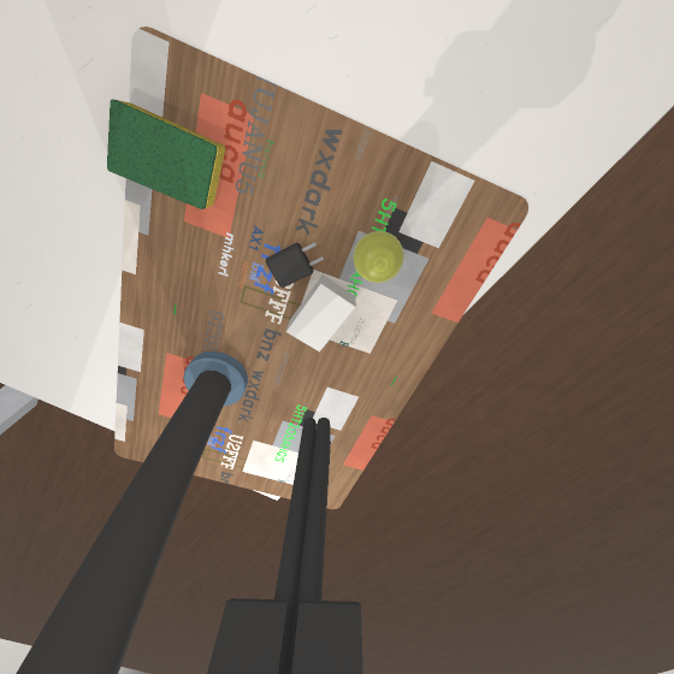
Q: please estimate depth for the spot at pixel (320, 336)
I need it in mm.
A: approx. 413 millimeters
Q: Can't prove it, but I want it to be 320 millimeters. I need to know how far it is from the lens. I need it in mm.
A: approx. 413 millimeters
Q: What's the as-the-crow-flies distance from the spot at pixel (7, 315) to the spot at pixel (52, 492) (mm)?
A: approx. 1868 millimeters
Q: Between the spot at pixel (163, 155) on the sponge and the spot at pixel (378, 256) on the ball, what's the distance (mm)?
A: approx. 236 millimeters
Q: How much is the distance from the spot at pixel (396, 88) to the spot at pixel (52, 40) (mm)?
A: approx. 326 millimeters
